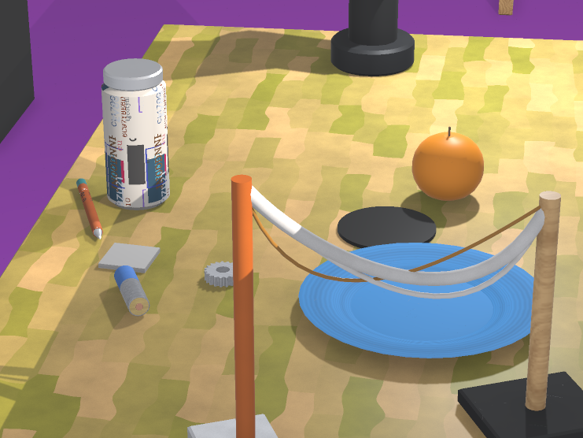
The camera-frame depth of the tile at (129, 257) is 1.7 m.
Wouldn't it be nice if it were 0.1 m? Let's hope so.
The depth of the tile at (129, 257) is 1.7 m.
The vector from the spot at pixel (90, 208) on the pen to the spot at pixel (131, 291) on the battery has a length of 0.2 m.
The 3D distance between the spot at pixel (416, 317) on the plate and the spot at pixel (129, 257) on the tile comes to 0.3 m.
